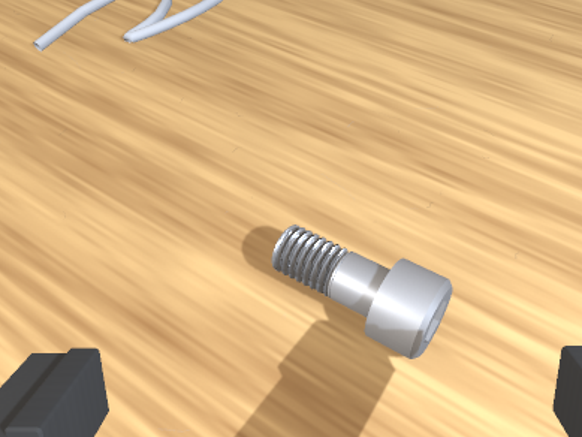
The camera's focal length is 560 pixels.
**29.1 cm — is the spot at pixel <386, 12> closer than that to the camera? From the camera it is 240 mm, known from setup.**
Yes

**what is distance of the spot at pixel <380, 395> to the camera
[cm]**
14.5

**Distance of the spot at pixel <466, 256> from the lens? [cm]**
16.6

